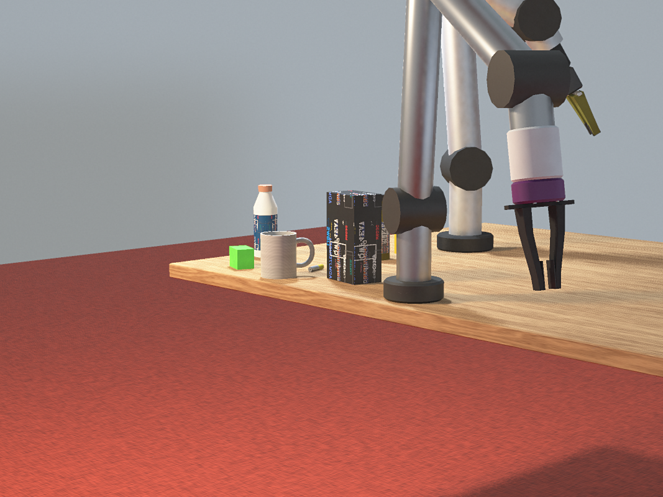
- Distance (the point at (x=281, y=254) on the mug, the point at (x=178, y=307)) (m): 3.4
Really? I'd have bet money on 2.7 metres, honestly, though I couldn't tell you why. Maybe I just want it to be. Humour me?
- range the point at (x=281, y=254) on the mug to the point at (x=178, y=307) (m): 3.4
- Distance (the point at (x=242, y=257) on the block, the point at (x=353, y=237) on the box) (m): 0.3
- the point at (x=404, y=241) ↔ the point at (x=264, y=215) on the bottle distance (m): 0.6
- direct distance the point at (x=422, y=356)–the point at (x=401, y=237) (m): 2.6
